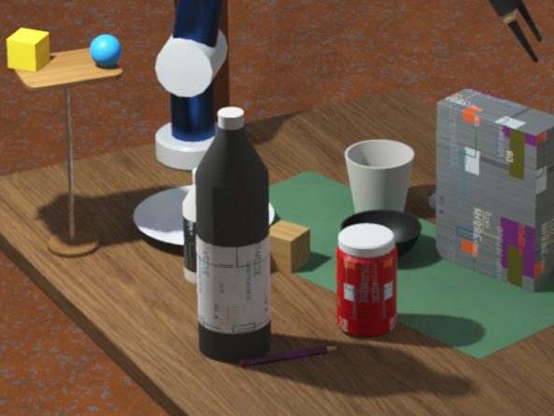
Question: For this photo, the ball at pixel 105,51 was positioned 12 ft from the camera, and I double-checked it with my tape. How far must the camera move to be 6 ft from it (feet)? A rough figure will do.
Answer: 6 ft.

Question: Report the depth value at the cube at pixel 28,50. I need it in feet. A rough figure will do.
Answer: About 12 ft.

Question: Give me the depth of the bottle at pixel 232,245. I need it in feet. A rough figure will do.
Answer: About 11 ft.

